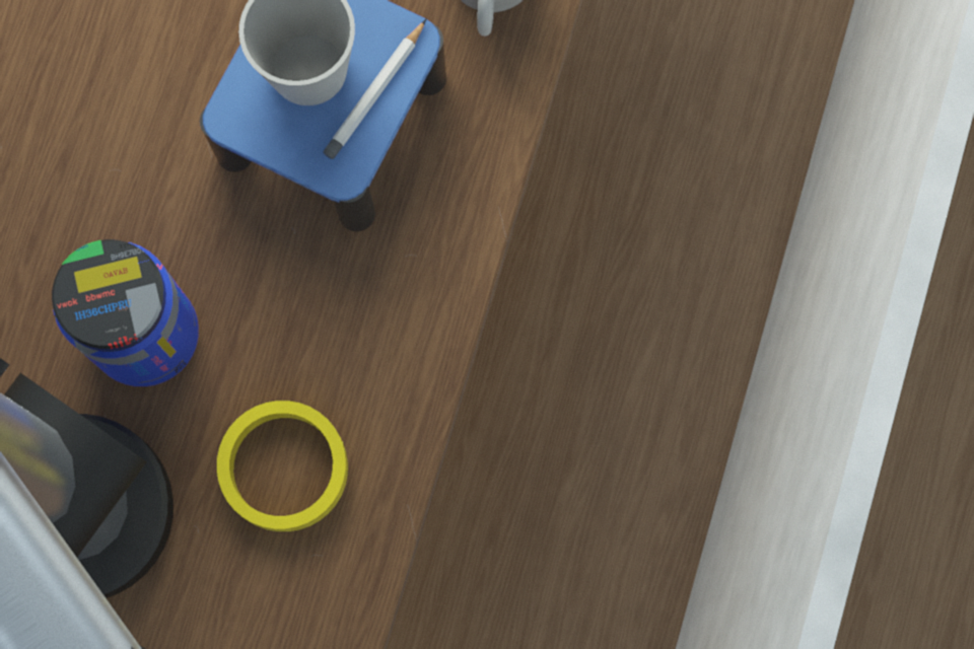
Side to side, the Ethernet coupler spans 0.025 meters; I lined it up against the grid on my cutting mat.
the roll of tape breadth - 0.09 meters
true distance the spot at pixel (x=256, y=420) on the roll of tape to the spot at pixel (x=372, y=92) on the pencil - 0.25 meters
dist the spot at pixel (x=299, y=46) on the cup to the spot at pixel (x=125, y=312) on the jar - 0.24 meters
